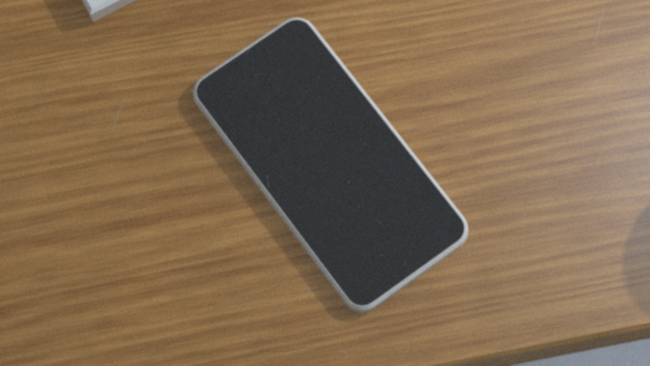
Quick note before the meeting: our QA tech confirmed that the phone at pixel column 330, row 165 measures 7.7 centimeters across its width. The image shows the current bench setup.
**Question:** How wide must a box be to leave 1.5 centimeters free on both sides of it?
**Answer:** Going by the figure you gave, it's 10.7 centimeters.

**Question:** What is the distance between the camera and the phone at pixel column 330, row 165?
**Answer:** 103.4 centimeters.

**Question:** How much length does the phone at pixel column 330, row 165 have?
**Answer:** 15.9 centimeters.

